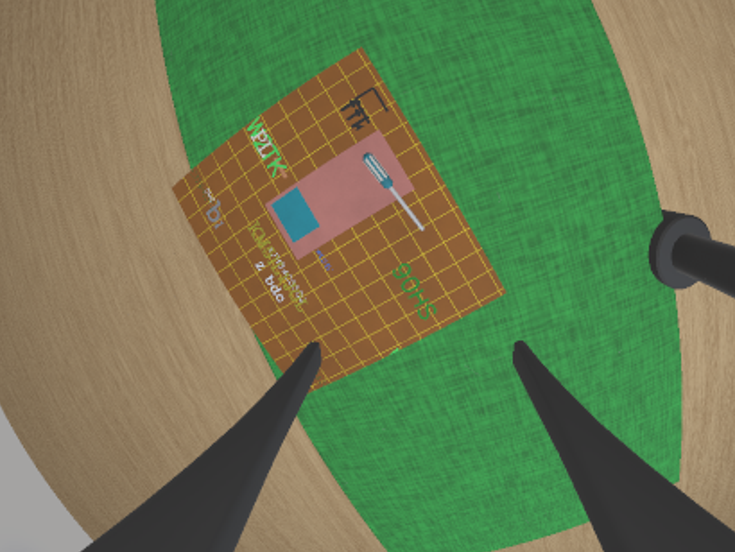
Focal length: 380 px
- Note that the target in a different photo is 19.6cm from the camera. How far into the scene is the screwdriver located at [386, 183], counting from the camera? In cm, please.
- approx. 37.2cm
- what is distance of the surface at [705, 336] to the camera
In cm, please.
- approx. 122.6cm
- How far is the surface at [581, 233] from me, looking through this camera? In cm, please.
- approx. 36.1cm
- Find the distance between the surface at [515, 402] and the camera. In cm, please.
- approx. 42.6cm
